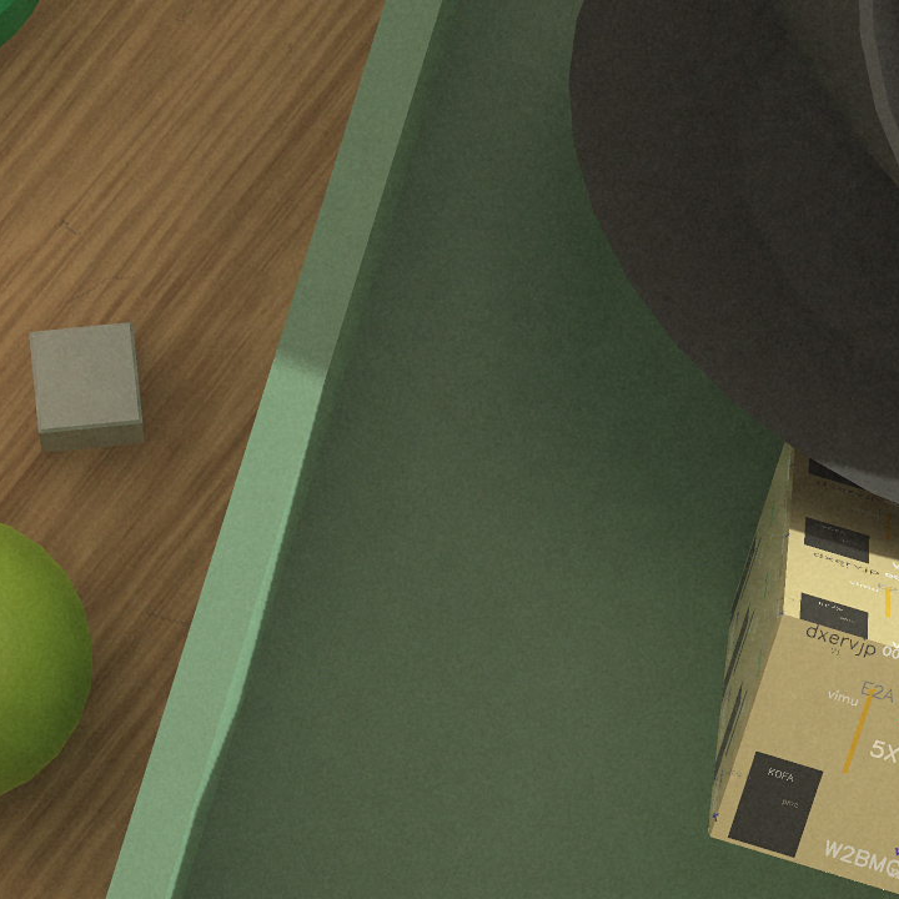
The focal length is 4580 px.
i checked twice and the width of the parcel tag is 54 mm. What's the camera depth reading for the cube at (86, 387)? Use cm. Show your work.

Actual size ≈ 2.6 cm
Endpoints: (35, 392), (137, 382)
Apparent size = √((137 − 35)² + (392 − 382)²) = 102 px
Depth = focal length × actual size / apparent size = 4580 × 2.6 / 102 = 116.7 cm
